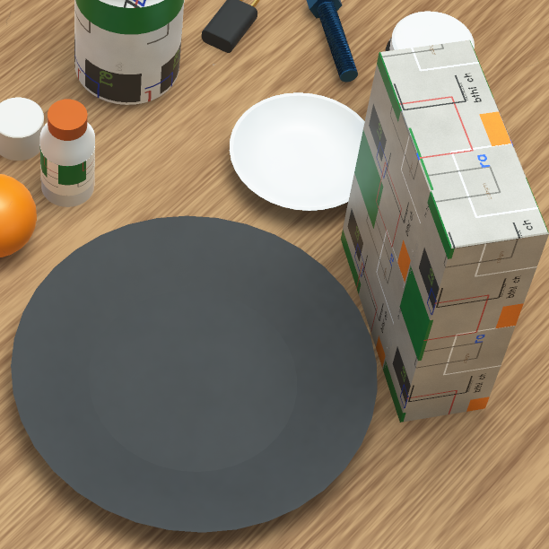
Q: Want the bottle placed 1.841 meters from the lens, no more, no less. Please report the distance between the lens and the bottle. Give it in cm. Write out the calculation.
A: Actual size ≈ 4.1 cm
Edges: (40, 152), (94, 152)
Size in the image = 94 - 40 = 54 px
Focal length ≈ 1800 px
Distance from the camera = focal length · actual size / size in the image = 1800 · 4.1 / 54 = 136.7 cm
